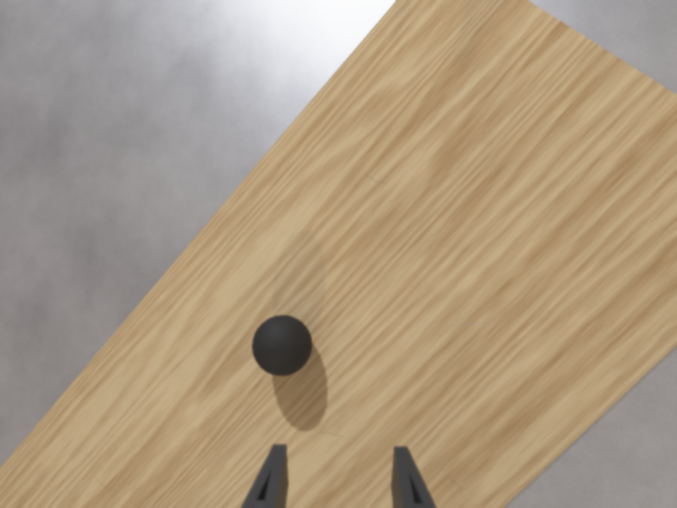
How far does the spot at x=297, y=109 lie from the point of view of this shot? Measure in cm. The camera is 23.4 centimeters from the spot at x=297, y=109.
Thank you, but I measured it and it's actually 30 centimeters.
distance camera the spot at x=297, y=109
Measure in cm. It's 30 centimeters away.
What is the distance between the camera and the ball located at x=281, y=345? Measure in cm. Depth: 24.7 centimeters.
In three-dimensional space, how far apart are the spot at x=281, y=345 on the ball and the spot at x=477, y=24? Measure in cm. Straight line: 23.1 centimeters.
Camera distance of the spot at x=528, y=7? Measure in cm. The camera is 26.2 centimeters from the spot at x=528, y=7.
